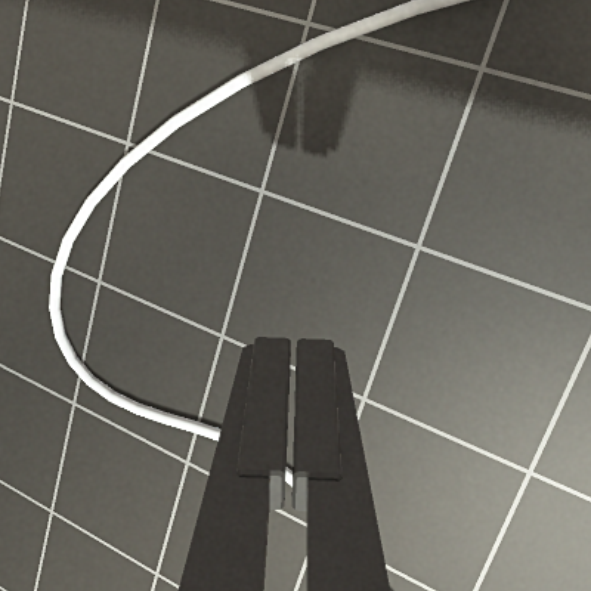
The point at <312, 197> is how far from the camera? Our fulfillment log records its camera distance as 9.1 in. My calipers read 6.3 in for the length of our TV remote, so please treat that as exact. 9.1 in.
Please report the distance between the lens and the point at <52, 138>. 10.5 in.
